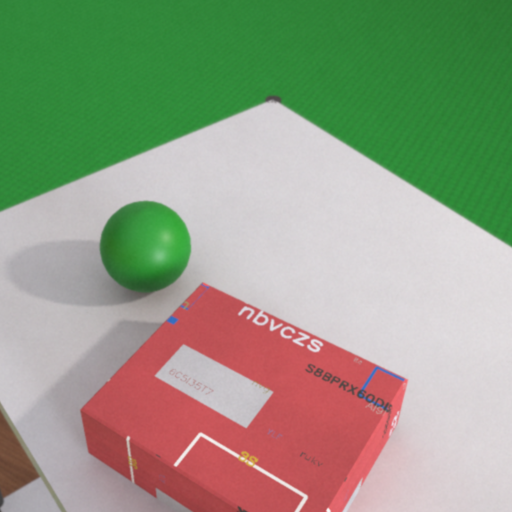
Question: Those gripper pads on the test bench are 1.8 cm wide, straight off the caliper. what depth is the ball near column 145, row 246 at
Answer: about 30.5 cm

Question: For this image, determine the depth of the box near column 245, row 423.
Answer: about 24.4 cm

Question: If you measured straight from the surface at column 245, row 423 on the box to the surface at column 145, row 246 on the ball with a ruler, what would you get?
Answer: about 8.9 cm

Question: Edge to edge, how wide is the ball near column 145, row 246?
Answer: about 3.8 cm

